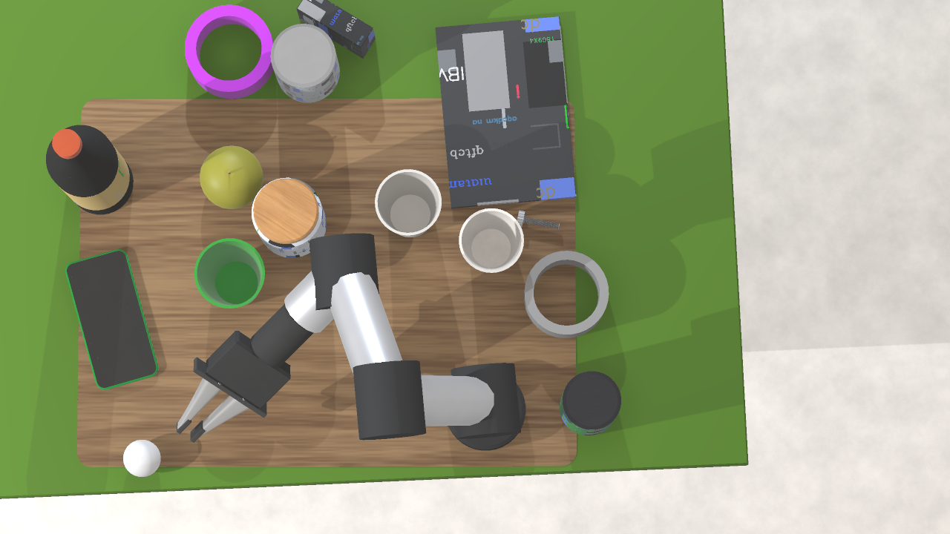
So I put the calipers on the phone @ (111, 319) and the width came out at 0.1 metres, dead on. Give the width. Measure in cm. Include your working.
Real size = 10.0 cm, as given
No estimate is needed, so the answer is 10.0 cm.
